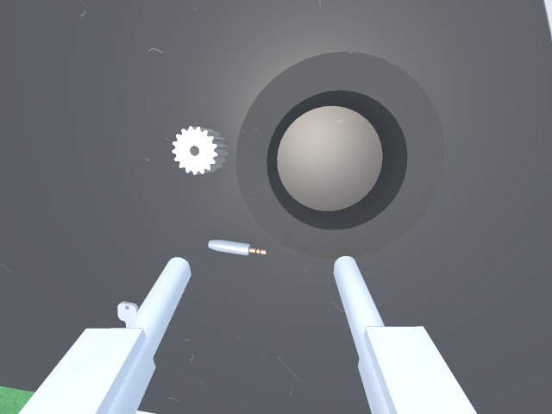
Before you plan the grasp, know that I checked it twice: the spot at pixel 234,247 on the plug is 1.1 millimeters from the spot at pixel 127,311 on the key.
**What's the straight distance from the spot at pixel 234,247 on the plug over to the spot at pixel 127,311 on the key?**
I think there's been a mix-up: it looks like 128 millimeters, not 1.1 millimeters.

